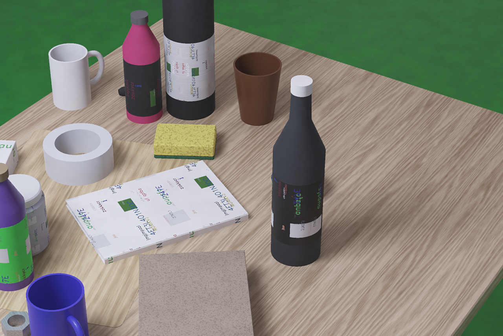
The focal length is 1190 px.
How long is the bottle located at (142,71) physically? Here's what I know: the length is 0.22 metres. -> 0.22 metres
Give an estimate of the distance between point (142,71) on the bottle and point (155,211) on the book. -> 0.31 metres
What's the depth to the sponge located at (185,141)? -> 2.13 metres
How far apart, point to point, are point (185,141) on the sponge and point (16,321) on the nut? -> 0.5 metres
